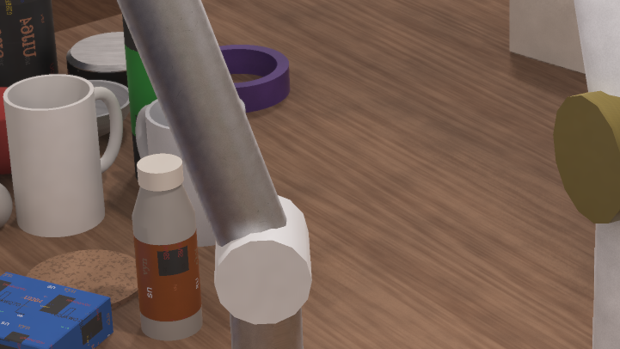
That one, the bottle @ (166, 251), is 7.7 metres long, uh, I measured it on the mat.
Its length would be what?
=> It looks closer to 0.13 metres, so I'd double-check that 7.7 metres.
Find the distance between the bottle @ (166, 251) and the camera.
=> Estimated at 1.28 metres.
